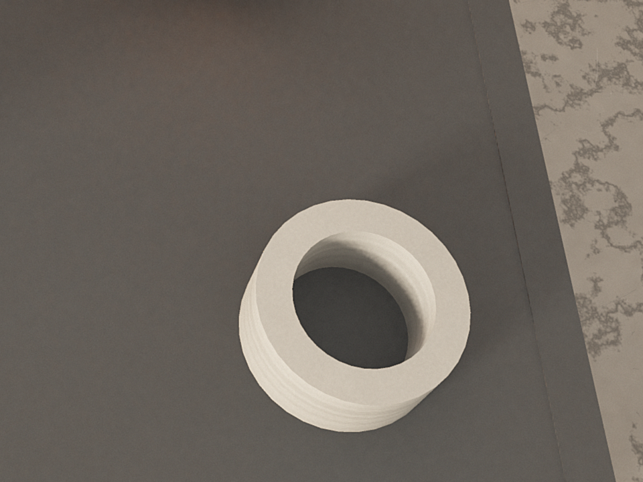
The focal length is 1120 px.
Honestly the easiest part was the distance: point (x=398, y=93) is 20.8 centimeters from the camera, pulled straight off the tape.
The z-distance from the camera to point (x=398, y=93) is 20.8 centimeters.
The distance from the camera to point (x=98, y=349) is 17.2 centimeters.
